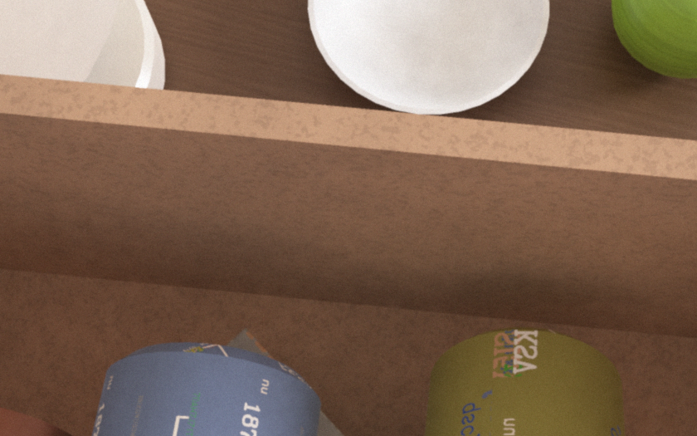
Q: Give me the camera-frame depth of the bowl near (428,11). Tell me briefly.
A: Approximately 543 mm.
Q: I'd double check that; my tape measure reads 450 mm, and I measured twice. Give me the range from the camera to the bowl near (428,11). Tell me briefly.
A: Based on your figure, 450 mm.
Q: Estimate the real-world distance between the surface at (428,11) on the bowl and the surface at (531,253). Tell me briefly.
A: Straight line: 174 mm.
